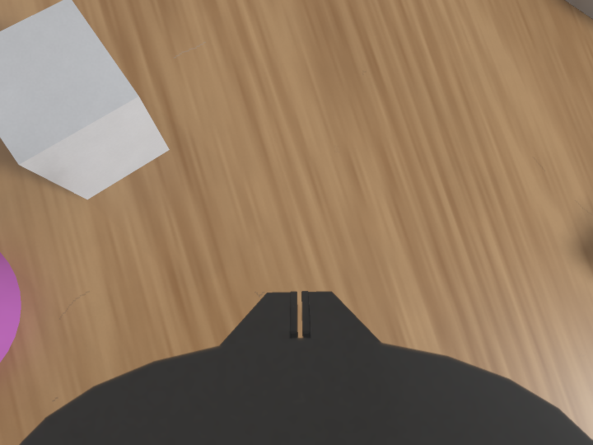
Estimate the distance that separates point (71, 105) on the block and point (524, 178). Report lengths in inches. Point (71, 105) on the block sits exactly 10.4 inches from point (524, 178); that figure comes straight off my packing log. 10.4 inches
